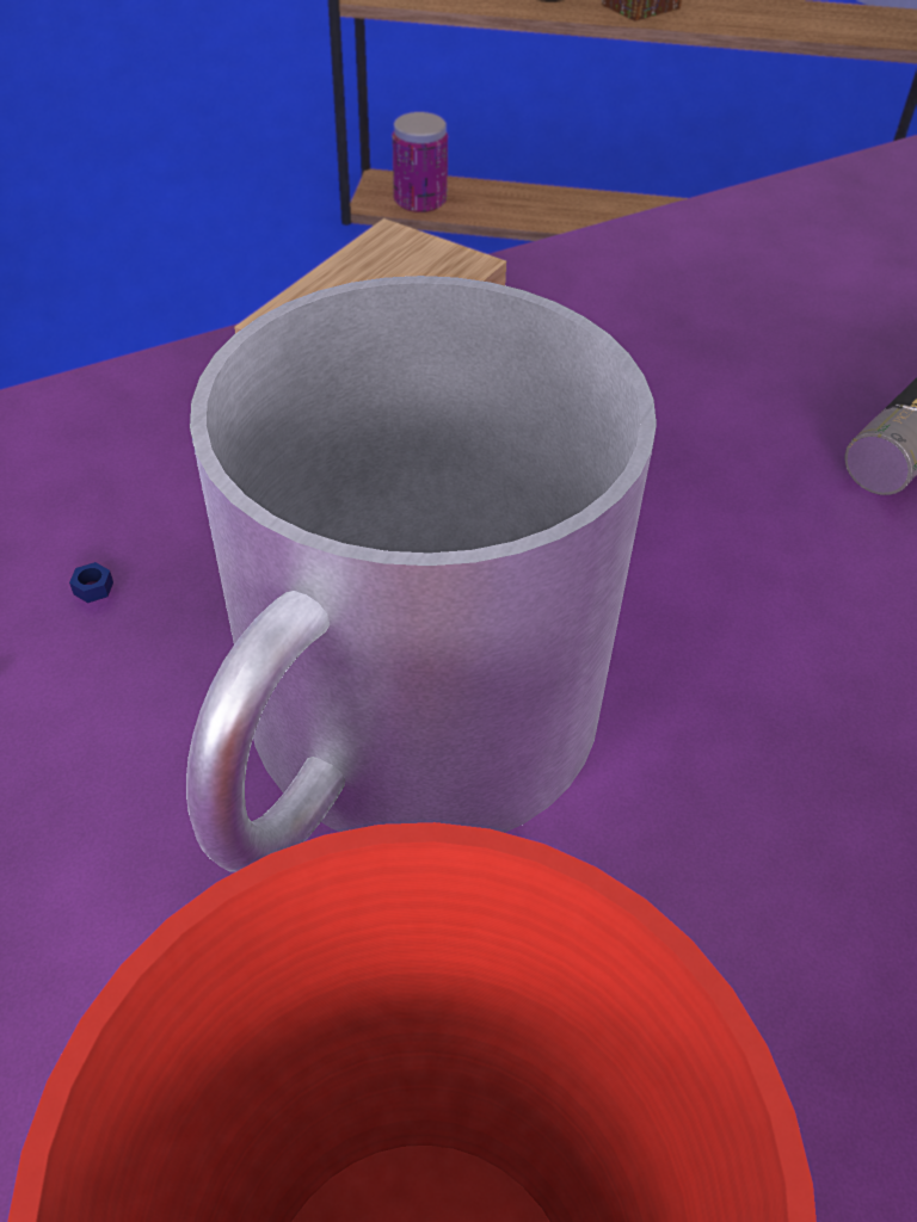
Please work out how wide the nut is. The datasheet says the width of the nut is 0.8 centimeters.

0.8 centimeters

